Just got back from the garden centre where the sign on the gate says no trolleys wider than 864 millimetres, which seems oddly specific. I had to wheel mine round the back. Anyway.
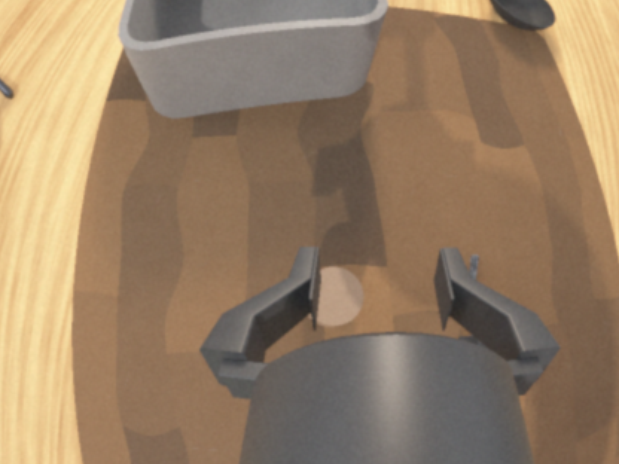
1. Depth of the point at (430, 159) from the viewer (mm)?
~257 millimetres
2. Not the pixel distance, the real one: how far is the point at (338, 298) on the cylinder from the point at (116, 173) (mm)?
~182 millimetres
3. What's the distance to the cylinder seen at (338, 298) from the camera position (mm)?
~194 millimetres
